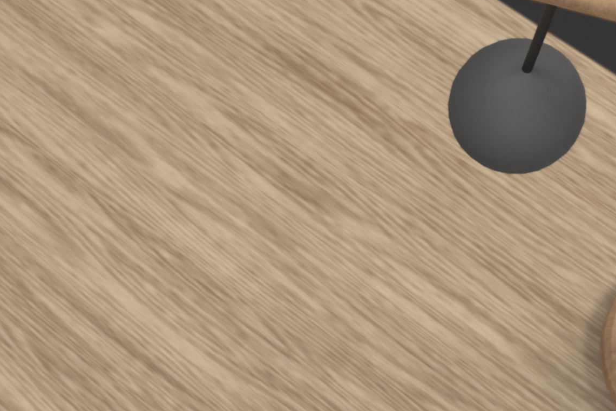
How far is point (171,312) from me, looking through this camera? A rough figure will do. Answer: 55 centimetres.
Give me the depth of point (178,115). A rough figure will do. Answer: I'd say 60 centimetres.
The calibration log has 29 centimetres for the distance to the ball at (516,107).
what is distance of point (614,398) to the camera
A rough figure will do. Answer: That's 53 centimetres.
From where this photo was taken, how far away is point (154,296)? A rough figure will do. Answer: That's 55 centimetres.
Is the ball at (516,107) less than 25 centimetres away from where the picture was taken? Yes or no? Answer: No.
